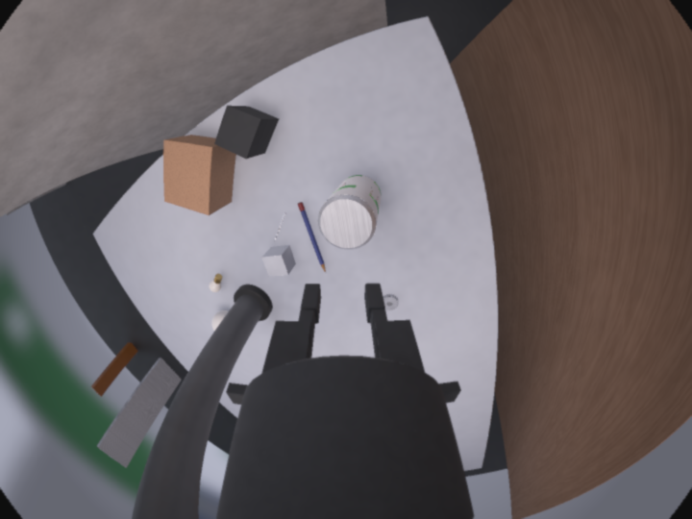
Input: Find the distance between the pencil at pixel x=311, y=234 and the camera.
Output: about 42.4 cm
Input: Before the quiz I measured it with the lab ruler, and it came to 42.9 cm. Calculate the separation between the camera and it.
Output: 42.9 cm
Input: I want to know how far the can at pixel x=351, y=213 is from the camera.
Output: about 27.7 cm
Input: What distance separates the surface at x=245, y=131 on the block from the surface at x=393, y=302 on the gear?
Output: about 37.7 cm
